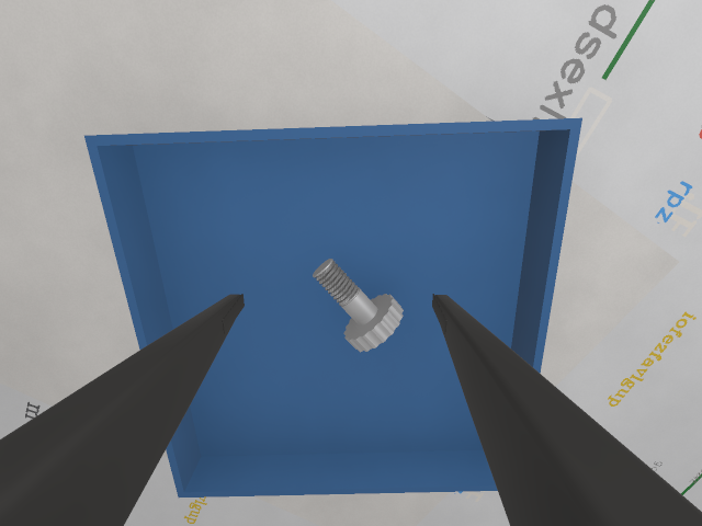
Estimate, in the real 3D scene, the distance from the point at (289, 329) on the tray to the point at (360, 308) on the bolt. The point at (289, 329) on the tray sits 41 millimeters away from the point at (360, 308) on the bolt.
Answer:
41 millimeters
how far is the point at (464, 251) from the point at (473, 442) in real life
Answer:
roughly 103 millimeters
